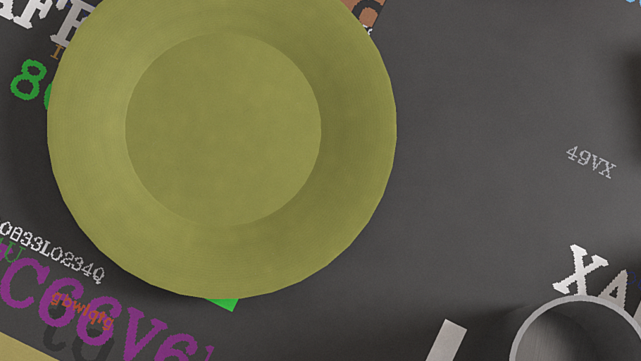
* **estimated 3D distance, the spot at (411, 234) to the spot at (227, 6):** 16.9 cm
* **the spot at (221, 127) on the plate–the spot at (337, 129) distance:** 6.7 cm
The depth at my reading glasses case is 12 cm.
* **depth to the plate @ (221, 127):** 84.7 cm
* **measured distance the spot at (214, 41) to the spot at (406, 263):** 17 cm
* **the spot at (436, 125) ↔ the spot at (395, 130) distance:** 3.2 cm
